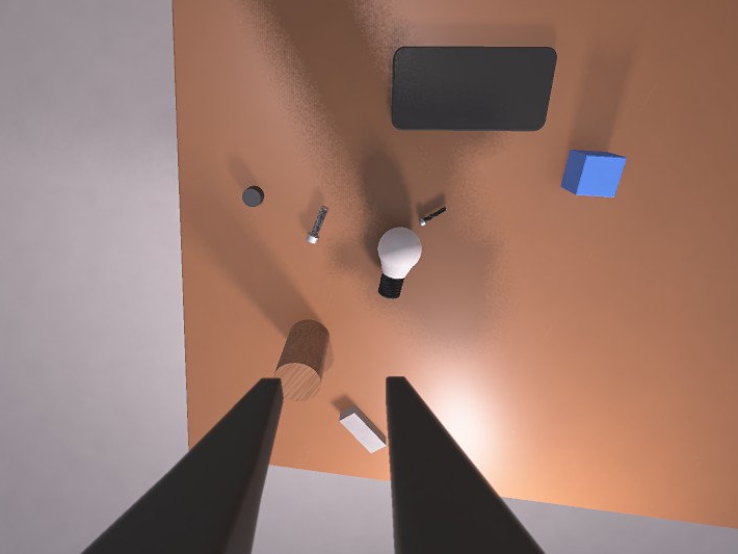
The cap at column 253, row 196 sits 41.7 cm from the camera.
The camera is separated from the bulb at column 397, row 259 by 40.9 cm.
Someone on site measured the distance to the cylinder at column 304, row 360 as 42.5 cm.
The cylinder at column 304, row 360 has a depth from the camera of 42.5 cm.
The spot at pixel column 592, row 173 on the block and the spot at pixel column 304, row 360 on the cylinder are 33.8 cm apart.
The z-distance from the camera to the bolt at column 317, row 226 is 43.5 cm.
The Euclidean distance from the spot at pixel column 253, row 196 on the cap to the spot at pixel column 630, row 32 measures 38.3 cm.
